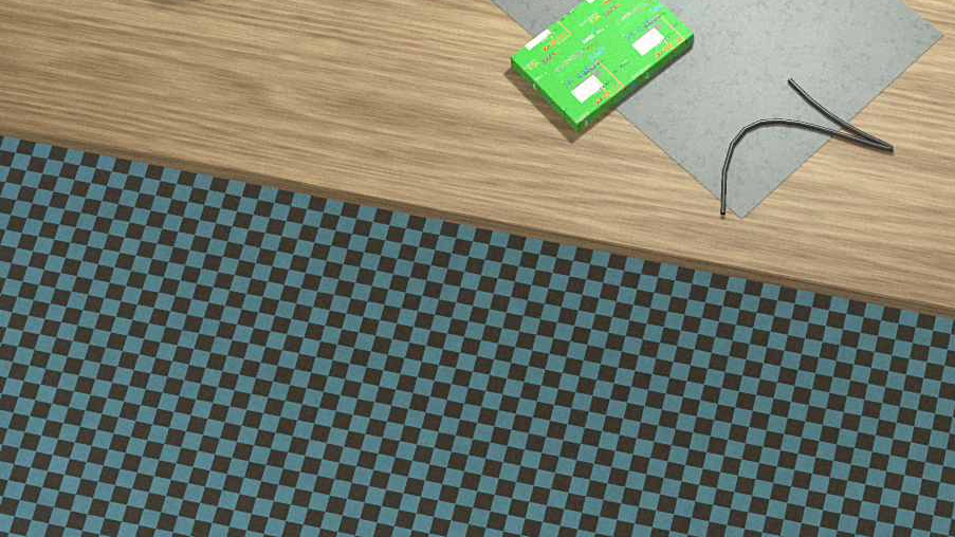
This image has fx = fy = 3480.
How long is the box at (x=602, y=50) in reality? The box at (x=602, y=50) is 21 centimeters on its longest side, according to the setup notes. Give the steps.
Real span = 21.0 cm (your figure)
There's nothing to calculate: the length is 21.0 cm.
